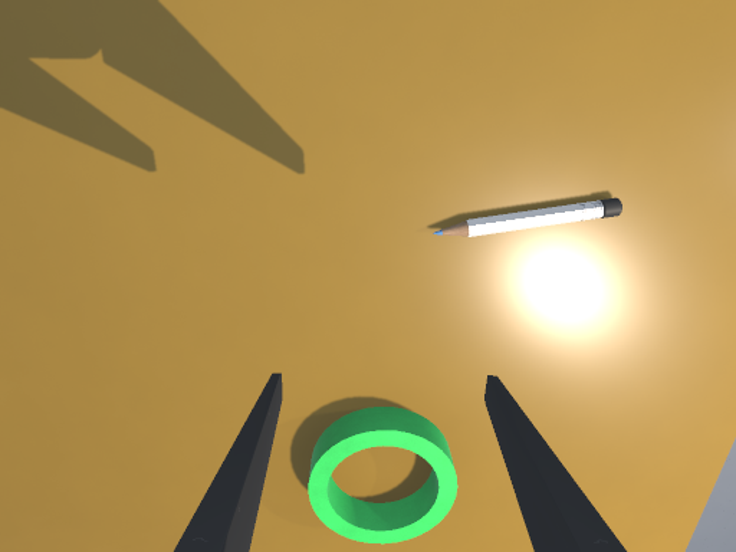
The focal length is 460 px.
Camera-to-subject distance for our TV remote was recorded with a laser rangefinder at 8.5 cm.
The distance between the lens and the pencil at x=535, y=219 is 26.1 cm.
